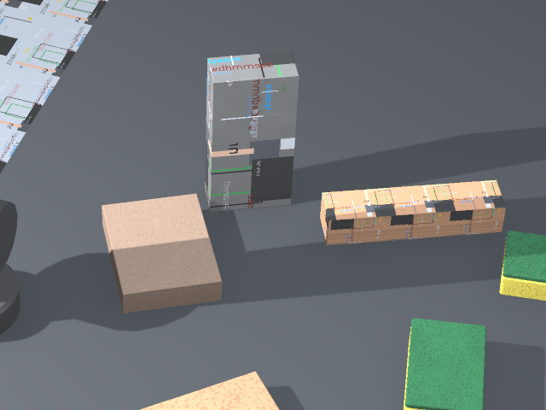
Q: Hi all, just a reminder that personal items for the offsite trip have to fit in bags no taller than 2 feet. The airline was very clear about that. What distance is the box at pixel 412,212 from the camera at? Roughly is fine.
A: 6 feet
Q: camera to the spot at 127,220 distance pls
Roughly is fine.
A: 6 feet
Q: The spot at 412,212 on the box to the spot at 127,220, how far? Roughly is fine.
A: 1 foot
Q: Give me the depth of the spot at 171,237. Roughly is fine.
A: 6 feet
